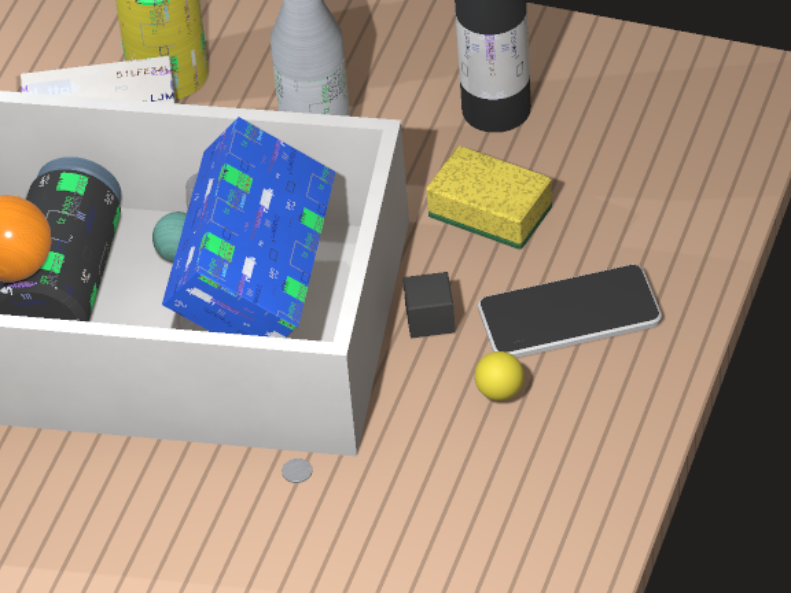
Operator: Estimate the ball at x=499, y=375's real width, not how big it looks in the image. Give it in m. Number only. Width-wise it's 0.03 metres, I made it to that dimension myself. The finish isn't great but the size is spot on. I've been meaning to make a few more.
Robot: 0.03
